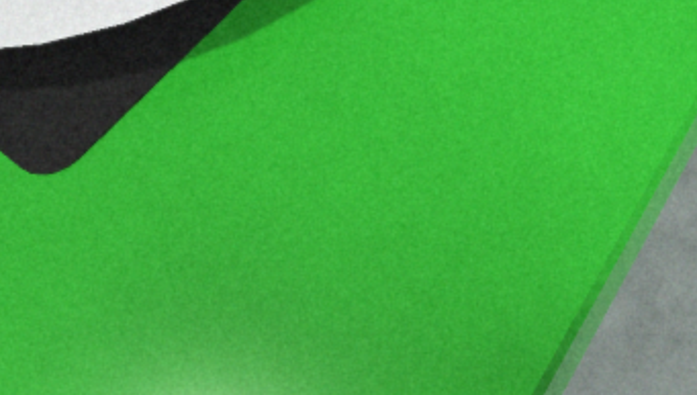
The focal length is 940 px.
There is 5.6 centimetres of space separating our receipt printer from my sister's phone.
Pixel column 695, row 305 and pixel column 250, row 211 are 69.1 centimetres apart.
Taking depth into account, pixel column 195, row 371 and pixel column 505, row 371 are 7.3 centimetres apart.
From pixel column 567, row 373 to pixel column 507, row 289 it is 2.6 centimetres.
